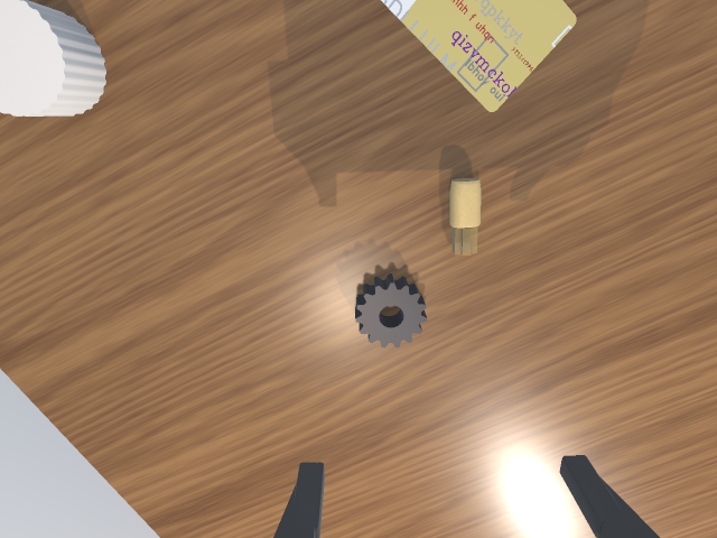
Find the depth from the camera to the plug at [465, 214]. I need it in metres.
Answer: 0.214 m
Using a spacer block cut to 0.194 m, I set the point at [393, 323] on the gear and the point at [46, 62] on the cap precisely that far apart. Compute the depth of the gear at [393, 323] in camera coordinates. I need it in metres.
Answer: 0.236 m
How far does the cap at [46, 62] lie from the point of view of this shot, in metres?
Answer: 0.17 m
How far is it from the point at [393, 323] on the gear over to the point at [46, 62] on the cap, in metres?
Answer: 0.194 m
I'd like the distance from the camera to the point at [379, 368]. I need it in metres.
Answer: 0.257 m
